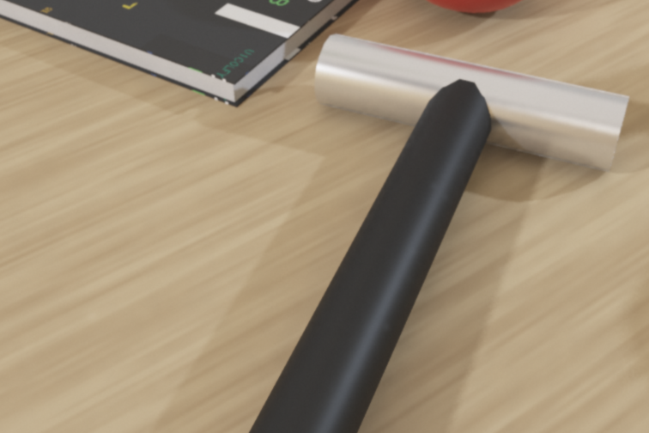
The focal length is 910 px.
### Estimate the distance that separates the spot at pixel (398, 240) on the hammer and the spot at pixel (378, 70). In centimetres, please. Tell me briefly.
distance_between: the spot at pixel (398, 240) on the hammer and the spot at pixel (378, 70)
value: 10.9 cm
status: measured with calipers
It's 10.9 cm, as stated.

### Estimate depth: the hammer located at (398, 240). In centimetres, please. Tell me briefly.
The depth is 32.3 cm.

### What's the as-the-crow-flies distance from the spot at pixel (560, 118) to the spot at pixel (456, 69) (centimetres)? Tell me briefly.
5.1 cm

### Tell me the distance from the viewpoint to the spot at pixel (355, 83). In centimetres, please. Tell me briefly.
40.7 cm.

